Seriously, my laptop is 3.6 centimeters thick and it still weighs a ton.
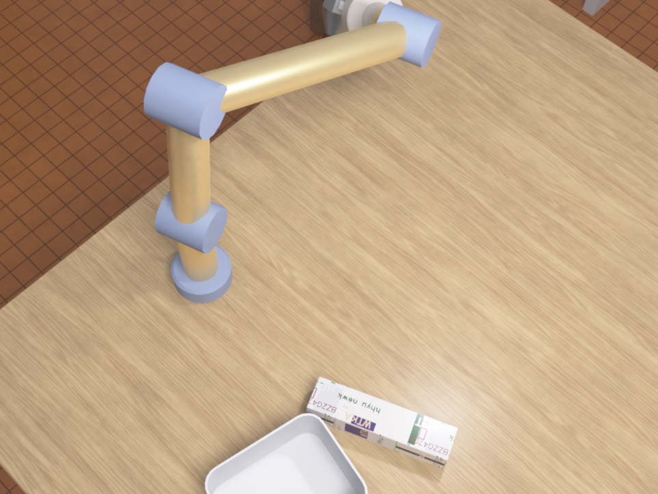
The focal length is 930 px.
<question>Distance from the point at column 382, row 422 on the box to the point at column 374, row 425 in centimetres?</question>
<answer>approximately 1.1 cm</answer>
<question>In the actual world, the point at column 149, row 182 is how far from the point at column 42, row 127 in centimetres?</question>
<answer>approximately 34.9 cm</answer>
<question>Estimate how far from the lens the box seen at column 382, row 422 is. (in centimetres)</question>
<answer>approximately 119.1 cm</answer>
